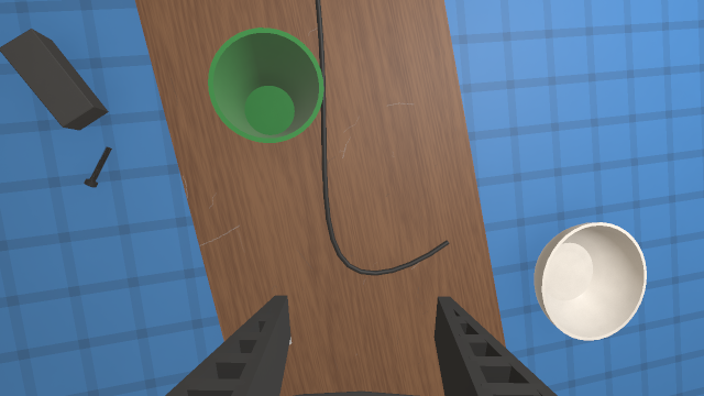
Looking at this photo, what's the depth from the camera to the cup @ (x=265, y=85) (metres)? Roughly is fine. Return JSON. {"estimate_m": 0.35}
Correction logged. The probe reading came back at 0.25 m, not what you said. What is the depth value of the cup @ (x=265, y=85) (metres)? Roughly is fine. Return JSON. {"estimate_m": 0.25}
